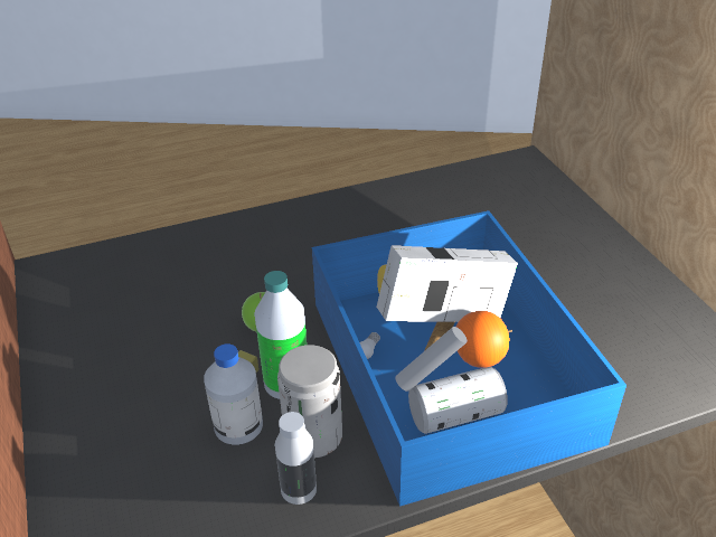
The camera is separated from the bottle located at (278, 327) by 1.027 meters.
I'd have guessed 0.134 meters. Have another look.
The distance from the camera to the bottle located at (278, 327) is 1.027 meters.
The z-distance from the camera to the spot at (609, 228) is 1.421 meters.
